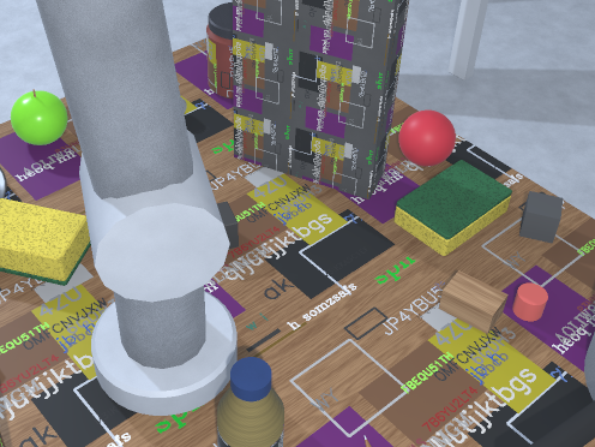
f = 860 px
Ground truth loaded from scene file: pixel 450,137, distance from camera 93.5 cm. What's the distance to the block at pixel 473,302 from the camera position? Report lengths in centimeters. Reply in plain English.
The camera is 79 cm from the block at pixel 473,302.
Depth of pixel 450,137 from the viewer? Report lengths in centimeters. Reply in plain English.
The camera is 93.5 cm from pixel 450,137.
